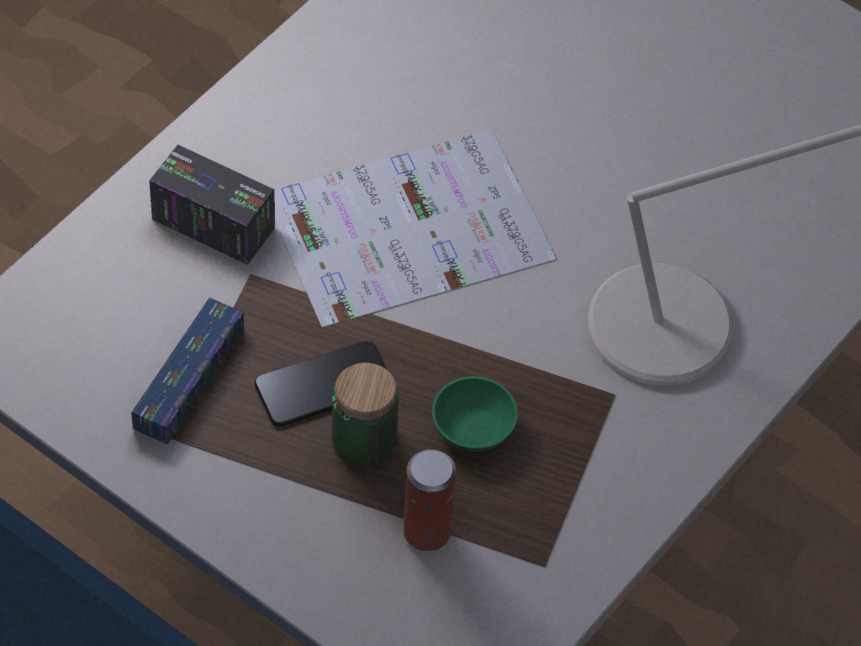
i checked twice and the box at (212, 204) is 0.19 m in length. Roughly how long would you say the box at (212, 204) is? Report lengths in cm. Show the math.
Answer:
Actual size: about 19.0 cm (your figure)
Answer: 19.0 cm
